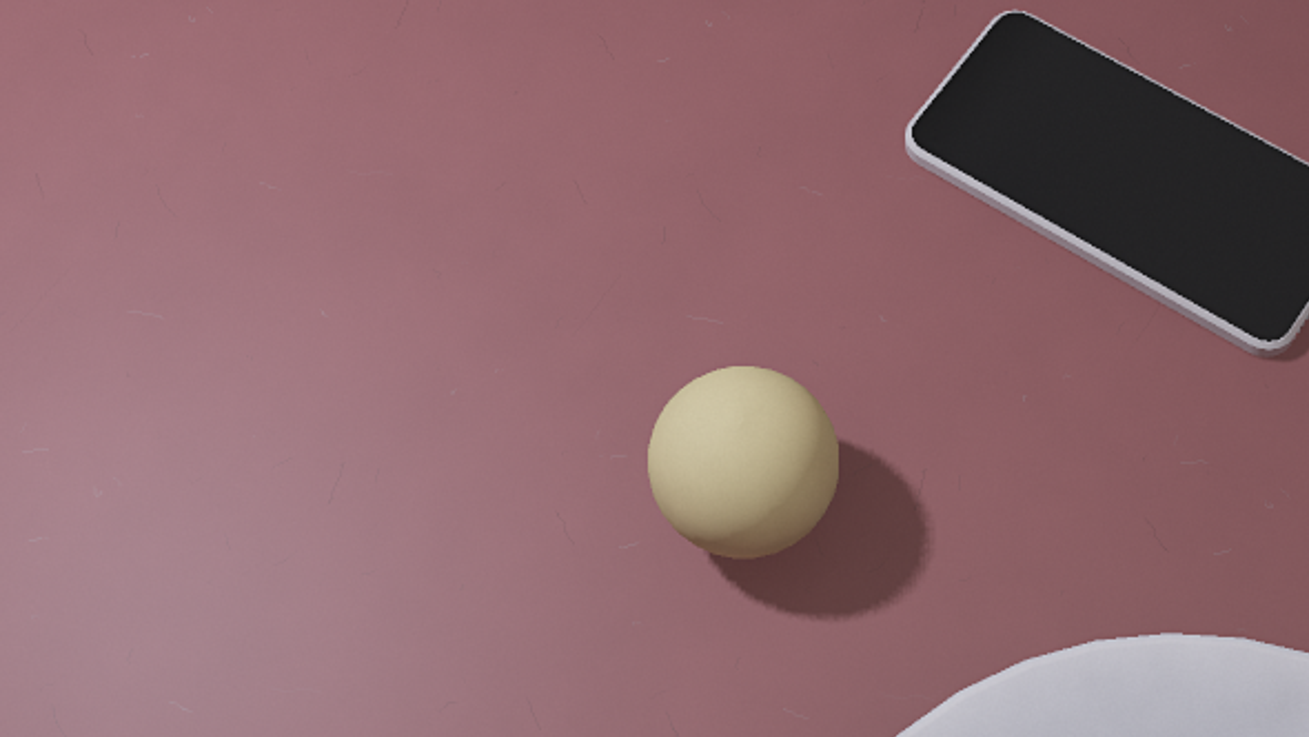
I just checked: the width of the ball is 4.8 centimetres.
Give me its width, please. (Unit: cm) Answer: 4.8
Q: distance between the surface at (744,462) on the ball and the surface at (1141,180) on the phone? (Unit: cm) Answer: 16
